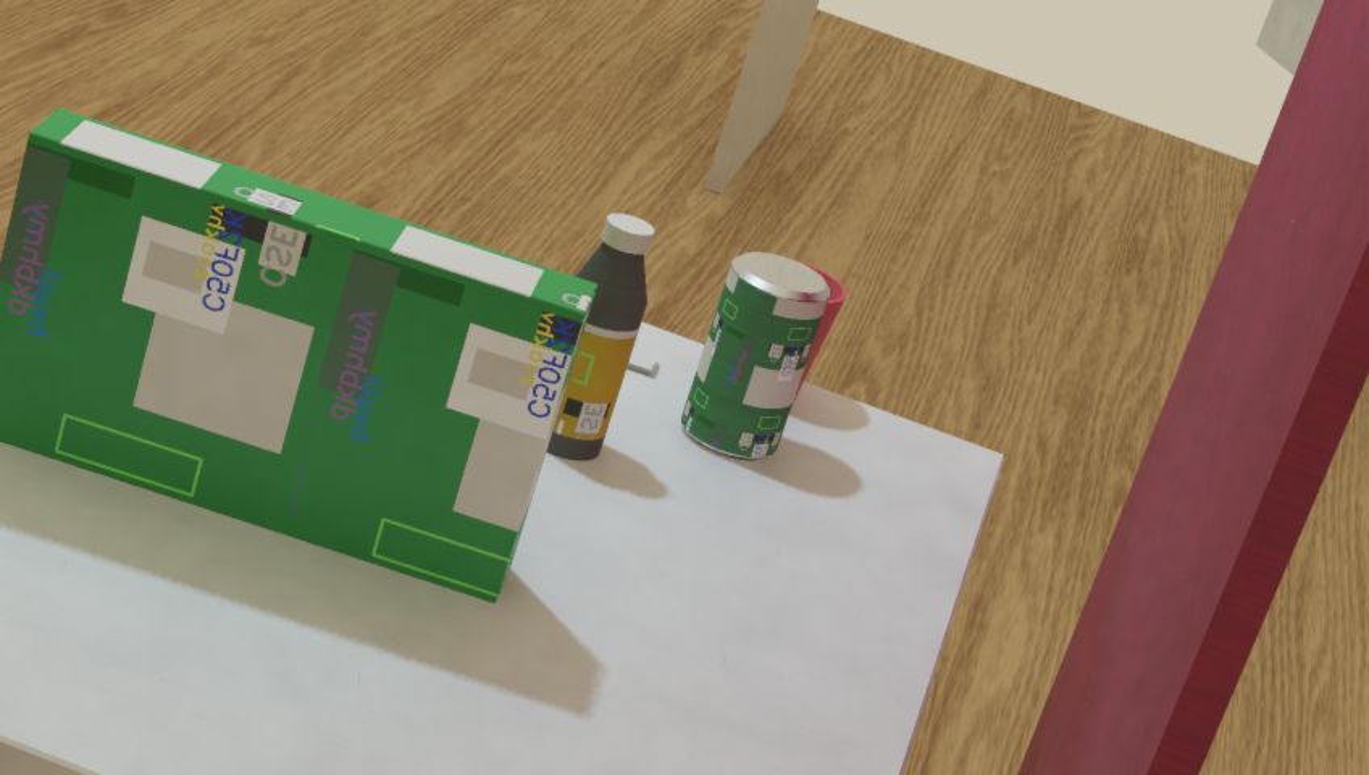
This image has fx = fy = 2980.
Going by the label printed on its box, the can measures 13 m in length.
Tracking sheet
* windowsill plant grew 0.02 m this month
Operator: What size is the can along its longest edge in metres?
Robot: About 0.13 m, going by the photo. Is 13 m a typo?
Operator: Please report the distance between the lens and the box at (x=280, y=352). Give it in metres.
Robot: It's roughly 1.61 m from the lens.
